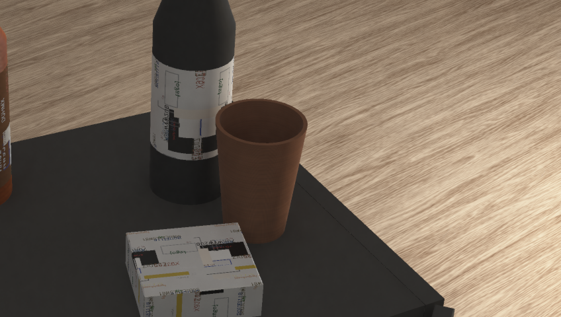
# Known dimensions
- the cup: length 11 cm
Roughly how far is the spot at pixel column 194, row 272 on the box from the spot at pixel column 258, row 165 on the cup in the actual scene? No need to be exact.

10 cm

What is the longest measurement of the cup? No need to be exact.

11 cm

